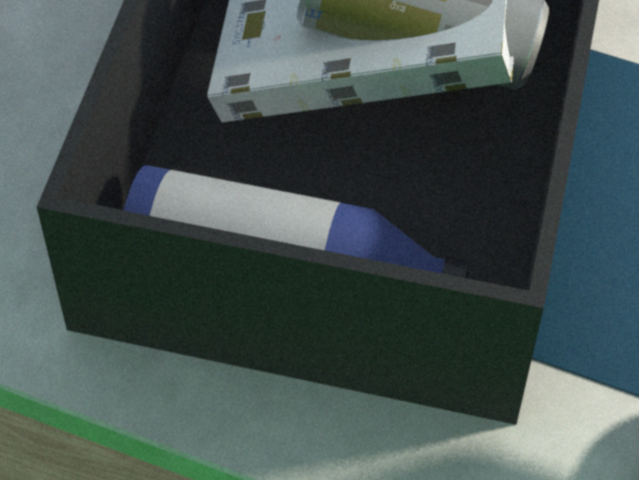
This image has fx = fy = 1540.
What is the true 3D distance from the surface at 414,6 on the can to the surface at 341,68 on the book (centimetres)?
5.3 cm.
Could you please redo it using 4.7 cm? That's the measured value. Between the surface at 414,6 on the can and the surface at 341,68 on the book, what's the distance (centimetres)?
4.7 cm.
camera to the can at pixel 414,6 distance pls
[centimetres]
75.4 cm.
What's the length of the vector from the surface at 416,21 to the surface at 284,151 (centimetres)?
13.2 cm.
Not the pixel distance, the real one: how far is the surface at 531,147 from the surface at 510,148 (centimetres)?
1.1 cm.
